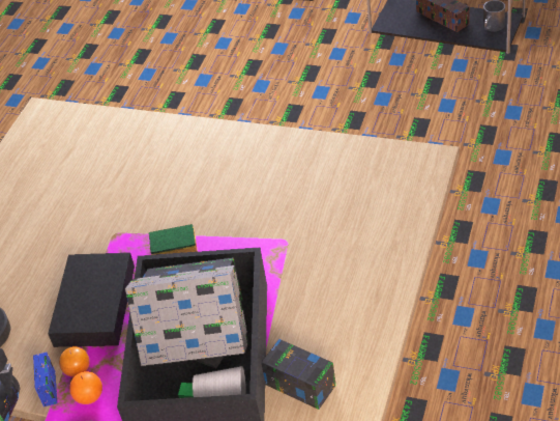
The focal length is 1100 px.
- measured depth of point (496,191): 335 cm
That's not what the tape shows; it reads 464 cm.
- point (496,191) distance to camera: 464 cm
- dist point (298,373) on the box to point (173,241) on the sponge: 69 cm
